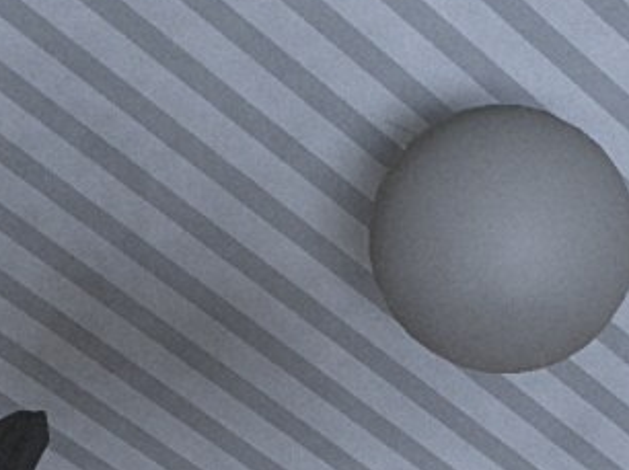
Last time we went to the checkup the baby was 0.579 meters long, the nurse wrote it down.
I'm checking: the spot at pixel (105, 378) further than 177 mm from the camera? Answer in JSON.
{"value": true}
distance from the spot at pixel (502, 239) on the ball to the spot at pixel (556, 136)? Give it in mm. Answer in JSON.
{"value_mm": 26}
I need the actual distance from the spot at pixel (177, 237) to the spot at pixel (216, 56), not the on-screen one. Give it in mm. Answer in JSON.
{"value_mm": 47}
